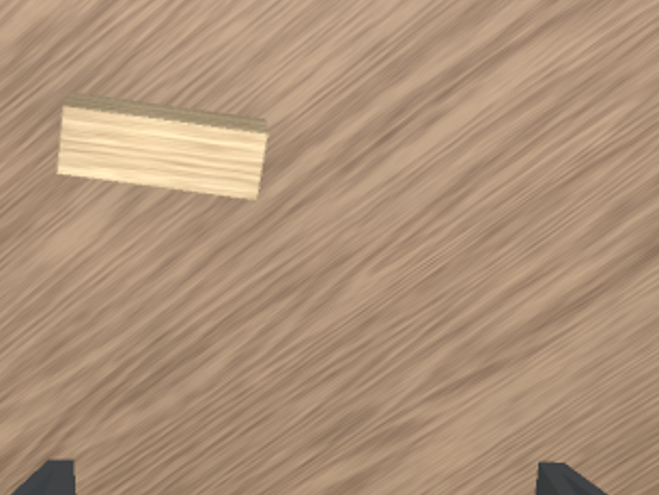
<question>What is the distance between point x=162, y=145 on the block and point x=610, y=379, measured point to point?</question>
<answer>27cm</answer>
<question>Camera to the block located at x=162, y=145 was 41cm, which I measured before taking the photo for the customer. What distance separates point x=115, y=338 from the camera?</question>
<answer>47.8cm</answer>
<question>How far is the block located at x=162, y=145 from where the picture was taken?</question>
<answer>41cm</answer>
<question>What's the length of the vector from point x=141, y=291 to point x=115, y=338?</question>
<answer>3.1cm</answer>
